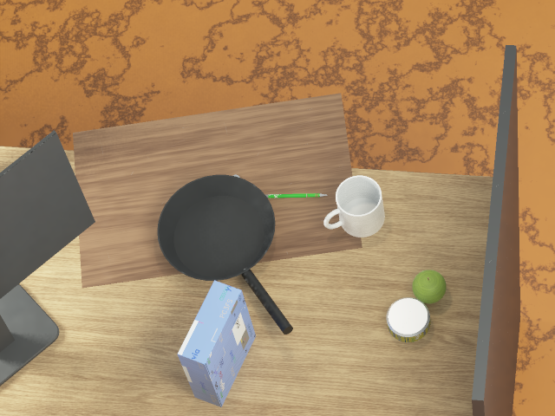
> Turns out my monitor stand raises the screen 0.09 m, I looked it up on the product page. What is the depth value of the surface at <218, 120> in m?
~4.08 m.
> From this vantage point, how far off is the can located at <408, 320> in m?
~3.78 m.
